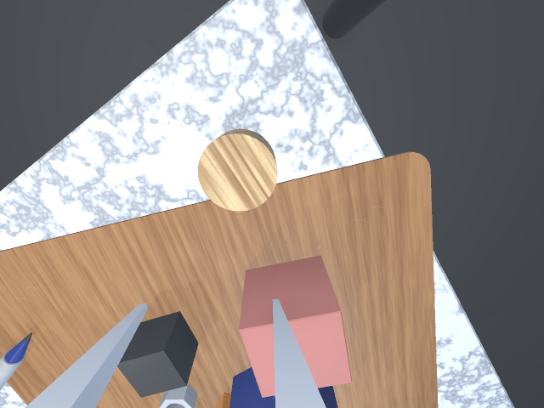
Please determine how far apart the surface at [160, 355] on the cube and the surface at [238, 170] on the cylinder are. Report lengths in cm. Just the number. 13.1
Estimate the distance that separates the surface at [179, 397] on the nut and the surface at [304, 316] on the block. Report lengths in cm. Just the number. 15.8
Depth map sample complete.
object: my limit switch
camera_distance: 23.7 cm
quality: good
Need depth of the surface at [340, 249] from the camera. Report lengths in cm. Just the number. 18.5
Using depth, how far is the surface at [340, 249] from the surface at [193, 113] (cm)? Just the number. 12.9
